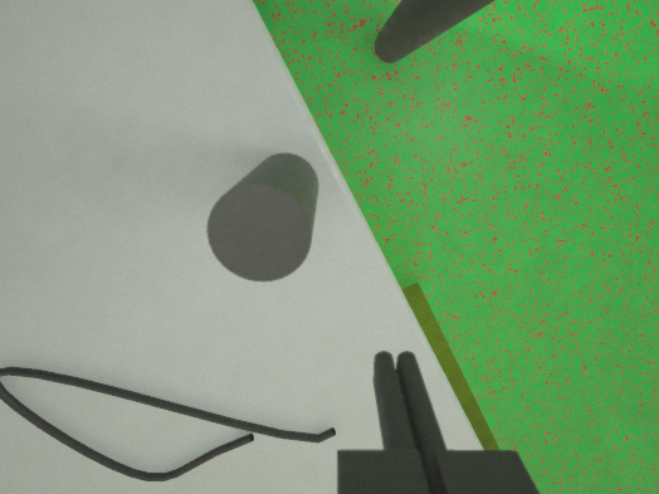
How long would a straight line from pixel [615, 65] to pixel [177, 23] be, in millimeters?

1223

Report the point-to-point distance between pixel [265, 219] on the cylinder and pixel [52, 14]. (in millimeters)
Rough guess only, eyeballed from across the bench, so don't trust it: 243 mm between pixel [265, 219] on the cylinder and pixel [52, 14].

132

